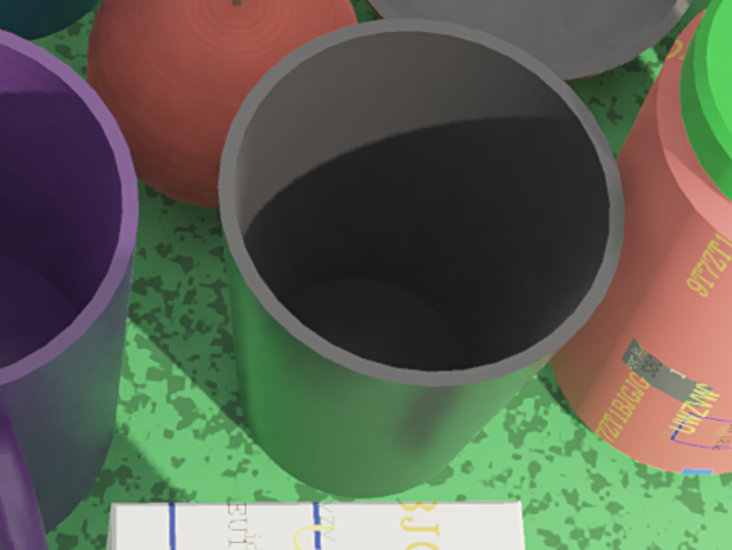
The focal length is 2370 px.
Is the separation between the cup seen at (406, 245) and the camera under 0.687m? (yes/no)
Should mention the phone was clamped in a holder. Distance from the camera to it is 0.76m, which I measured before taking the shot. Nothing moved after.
No
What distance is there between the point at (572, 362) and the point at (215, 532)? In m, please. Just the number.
0.251
